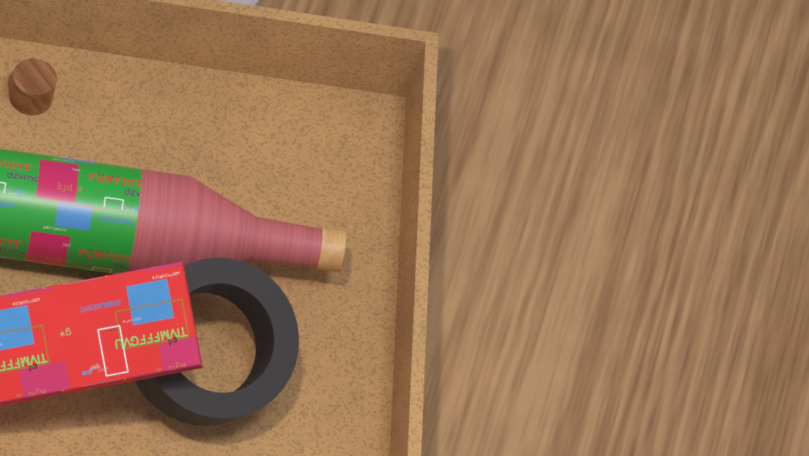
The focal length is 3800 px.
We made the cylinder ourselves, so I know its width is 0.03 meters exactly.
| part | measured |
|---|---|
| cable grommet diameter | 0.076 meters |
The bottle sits 2.55 meters from the camera.
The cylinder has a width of 0.03 meters.
